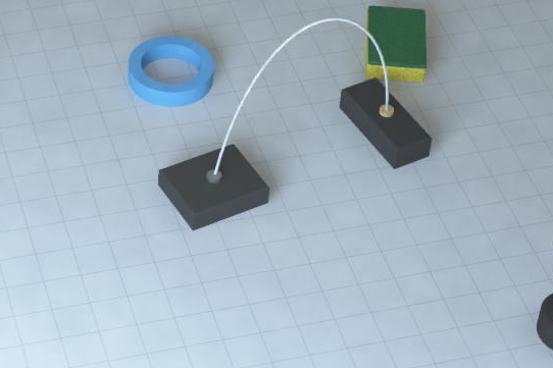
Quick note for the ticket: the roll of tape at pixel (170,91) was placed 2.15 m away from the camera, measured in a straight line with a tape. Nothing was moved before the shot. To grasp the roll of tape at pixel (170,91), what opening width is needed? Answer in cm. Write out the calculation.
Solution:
Depth = 215.0 cm (given)
Endpoints: (129, 69), (212, 73)
Size in pixels = √((212 - 129)² + (73 - 69)²) = 83 px
Focal length ≈ 1910 px
Physical size = depth · size in pixels / focal length = 215.0 · 83 / 1910 = 9.3 cm
